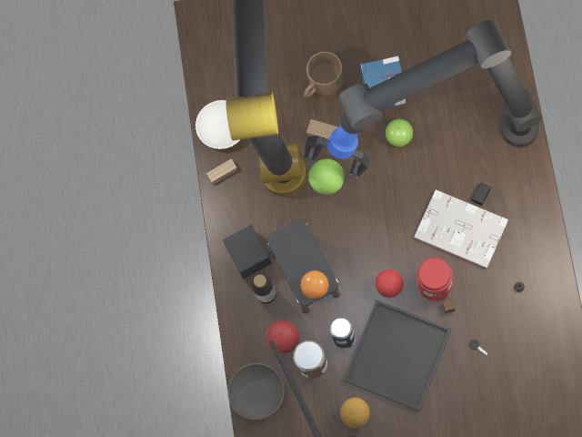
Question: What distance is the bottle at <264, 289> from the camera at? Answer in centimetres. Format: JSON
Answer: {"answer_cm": 378}

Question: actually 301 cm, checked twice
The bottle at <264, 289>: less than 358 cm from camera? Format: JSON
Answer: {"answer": true}

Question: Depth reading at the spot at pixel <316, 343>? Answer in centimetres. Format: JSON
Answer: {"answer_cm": 298}

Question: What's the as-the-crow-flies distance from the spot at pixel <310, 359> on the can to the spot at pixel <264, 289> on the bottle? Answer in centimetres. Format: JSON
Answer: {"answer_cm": 16}

